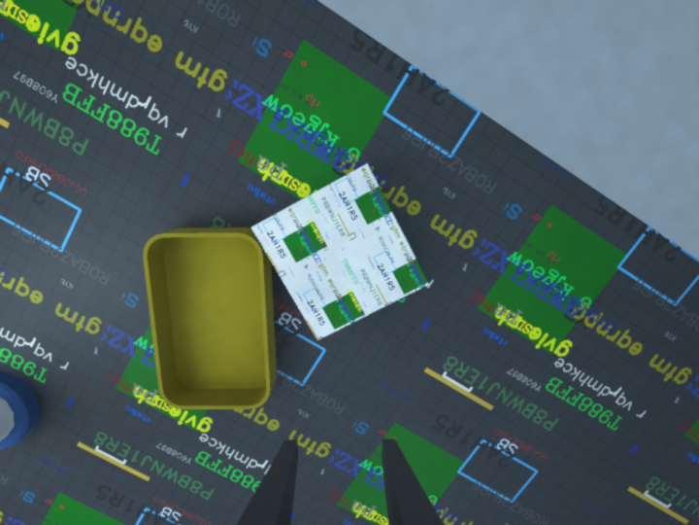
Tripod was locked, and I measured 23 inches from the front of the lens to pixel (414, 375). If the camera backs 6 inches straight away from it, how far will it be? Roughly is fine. 29 inches
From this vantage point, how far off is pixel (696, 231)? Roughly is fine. approx. 55 inches
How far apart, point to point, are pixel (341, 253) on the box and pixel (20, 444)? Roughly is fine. approx. 23 inches
